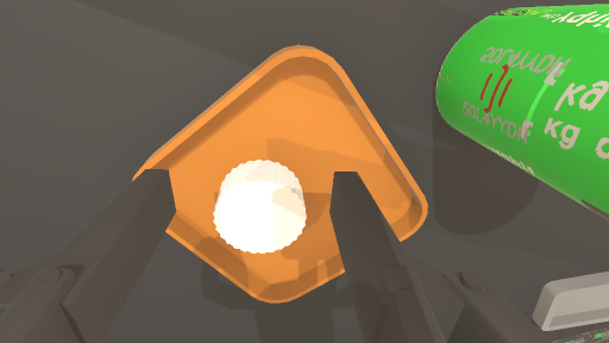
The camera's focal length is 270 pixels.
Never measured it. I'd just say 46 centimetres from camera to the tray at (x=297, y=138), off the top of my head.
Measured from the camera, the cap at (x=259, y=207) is 17 centimetres away.
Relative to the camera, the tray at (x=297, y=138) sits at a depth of 18 centimetres.
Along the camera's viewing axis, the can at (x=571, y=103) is 10 centimetres out.
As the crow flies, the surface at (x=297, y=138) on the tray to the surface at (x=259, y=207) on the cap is 5 centimetres.
